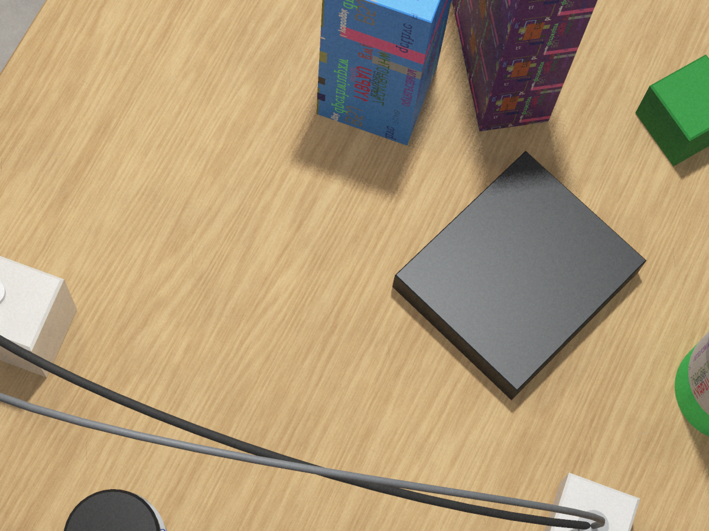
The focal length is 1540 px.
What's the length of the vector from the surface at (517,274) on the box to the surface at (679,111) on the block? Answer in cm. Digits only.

17.2

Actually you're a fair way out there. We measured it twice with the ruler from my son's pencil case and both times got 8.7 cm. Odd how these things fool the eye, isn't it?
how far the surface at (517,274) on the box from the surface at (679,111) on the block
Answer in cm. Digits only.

8.7

